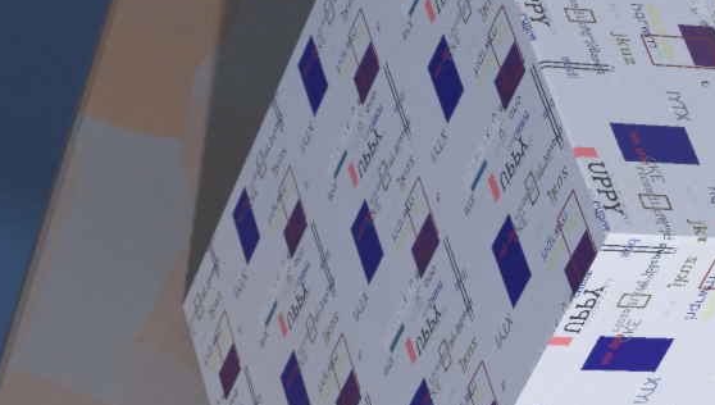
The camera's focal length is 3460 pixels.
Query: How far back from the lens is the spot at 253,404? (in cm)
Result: The depth is 96 cm.
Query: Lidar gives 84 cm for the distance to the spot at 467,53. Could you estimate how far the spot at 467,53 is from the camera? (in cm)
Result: 84 cm.
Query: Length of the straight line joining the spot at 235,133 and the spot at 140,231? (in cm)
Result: 6 cm
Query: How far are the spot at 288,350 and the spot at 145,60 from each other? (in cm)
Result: 18 cm
